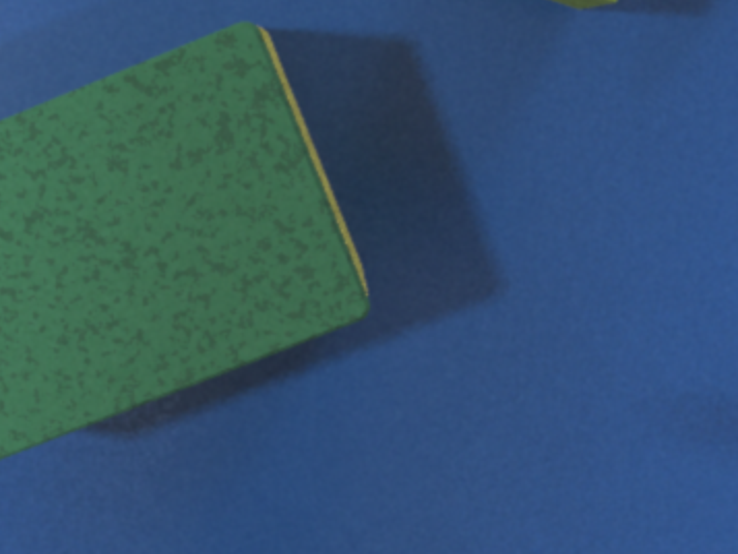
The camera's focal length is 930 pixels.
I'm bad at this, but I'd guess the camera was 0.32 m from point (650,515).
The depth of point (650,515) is 0.25 m.
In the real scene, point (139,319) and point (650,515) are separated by 0.15 m, point to point.
